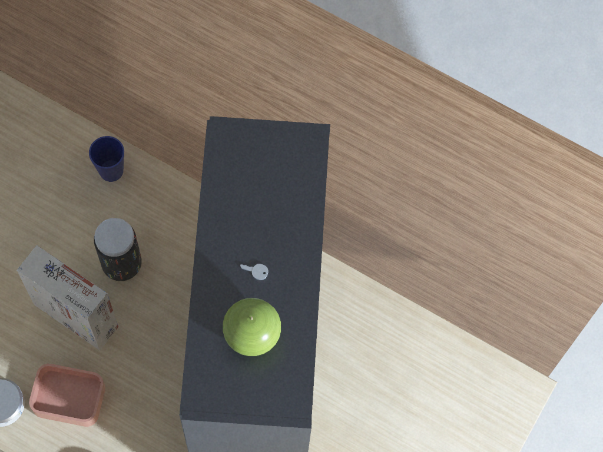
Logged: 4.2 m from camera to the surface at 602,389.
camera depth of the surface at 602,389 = 4.2 m
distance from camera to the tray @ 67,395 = 3.14 m
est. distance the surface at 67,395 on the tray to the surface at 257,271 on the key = 0.85 m
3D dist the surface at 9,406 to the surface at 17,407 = 0.02 m
